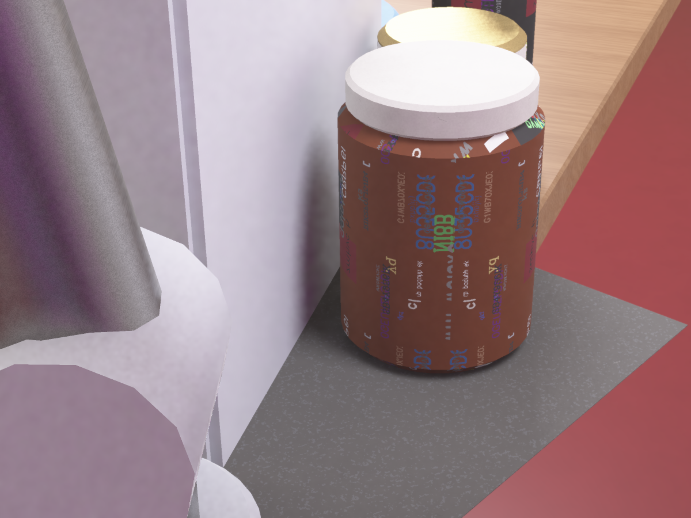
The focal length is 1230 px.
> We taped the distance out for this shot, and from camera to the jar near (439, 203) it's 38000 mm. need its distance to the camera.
I think there's been a mix-up: it looks like 494 mm, not 38000 mm.
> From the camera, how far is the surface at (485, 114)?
Approximately 482 mm
